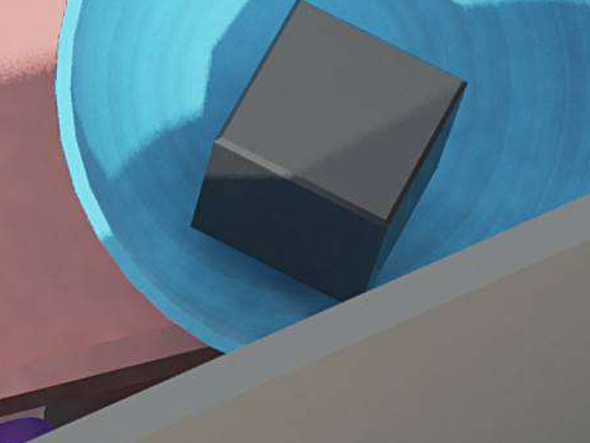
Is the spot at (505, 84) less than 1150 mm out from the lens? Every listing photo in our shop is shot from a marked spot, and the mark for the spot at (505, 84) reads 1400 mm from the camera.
No.

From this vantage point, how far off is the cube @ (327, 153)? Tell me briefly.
The distance from the camera to the cube @ (327, 153) is 1328 mm.

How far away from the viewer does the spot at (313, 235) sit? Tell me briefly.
The z-distance from the camera to the spot at (313, 235) is 1342 mm.

